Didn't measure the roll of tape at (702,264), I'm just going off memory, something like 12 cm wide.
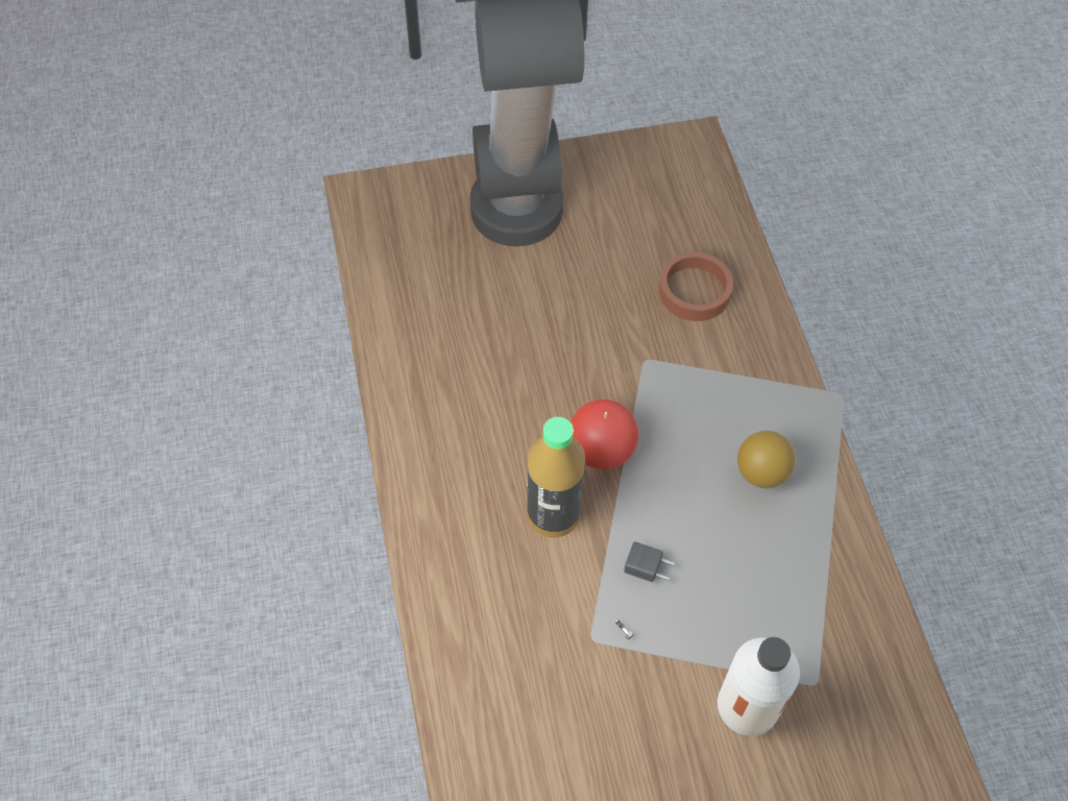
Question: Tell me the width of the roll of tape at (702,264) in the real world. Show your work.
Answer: Distance from the camera ≈ 157.2 cm
Edge pixels: (659, 286), (732, 286)
Apparent size = 732 - 659 = 73 px
Focal length ≈ 1240 px
Real size = distance from the camera * apparent size / focal length = 157.2 * 73 / 1240 = 9.3 cm
